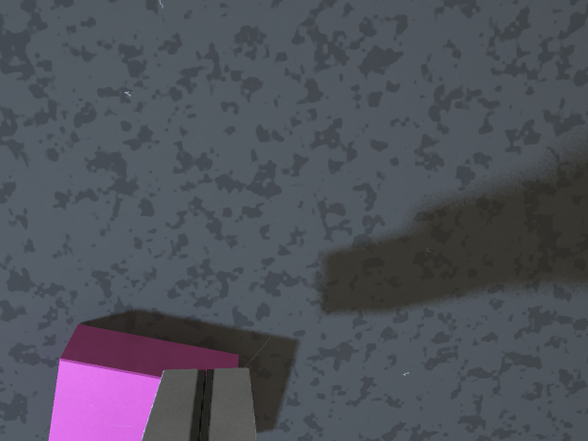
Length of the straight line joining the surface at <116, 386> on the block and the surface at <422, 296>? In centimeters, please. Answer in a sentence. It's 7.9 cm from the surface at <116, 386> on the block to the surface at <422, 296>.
No need to estimate: it's 7.9 cm.

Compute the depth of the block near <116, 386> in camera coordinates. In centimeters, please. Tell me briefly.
15.2 cm.

